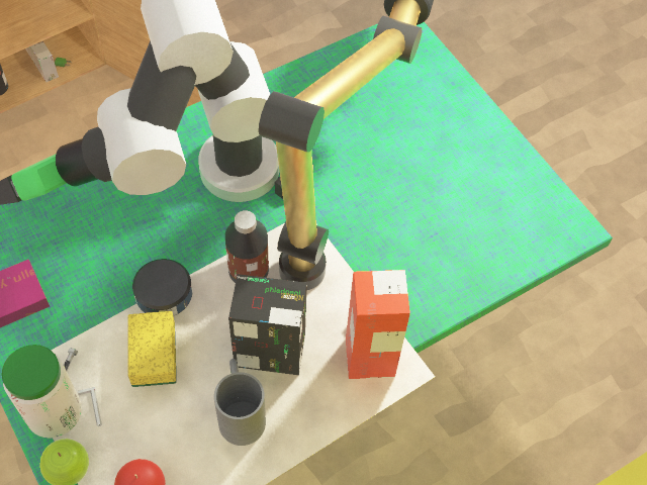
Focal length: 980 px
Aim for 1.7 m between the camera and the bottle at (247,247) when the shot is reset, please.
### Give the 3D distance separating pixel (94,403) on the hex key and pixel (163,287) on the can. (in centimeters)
19

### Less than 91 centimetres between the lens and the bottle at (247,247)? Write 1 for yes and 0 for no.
0

